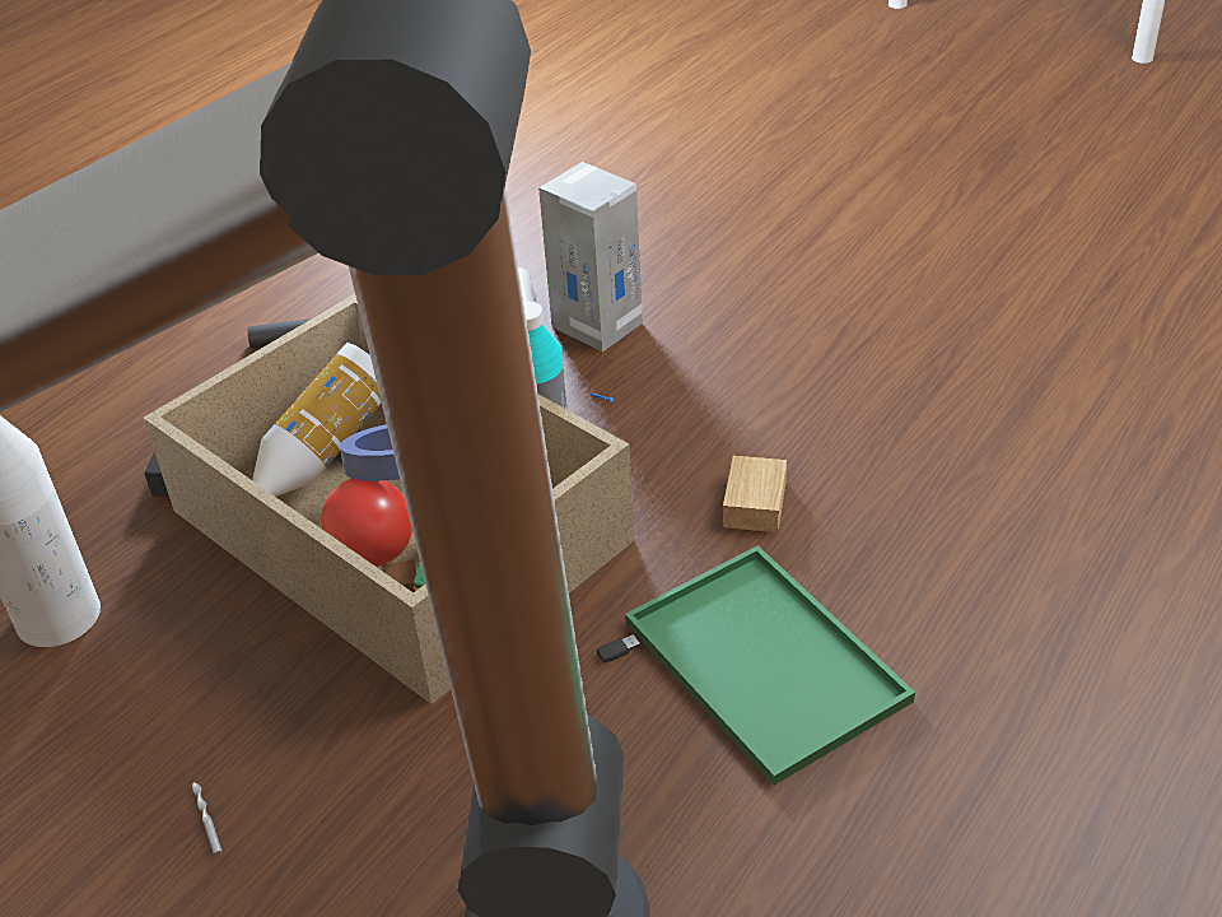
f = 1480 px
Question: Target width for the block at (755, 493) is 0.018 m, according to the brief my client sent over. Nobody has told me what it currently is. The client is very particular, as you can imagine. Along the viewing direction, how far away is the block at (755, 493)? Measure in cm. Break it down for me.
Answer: Real size ≈ 5.4 cm
Endpoints: (726, 490), (783, 497)
Apparent size = √((783 − 726)² + (497 − 490)²) = 57 px
Distance from the camera = focal length × real size / apparent size = 1480 × 5.4 / 57 = 140.2 cm
